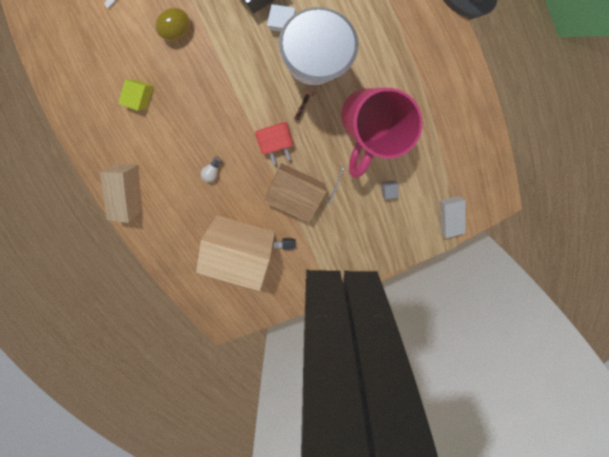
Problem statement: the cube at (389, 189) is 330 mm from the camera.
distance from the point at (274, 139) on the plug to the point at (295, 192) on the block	62 mm.
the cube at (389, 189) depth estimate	330 mm.
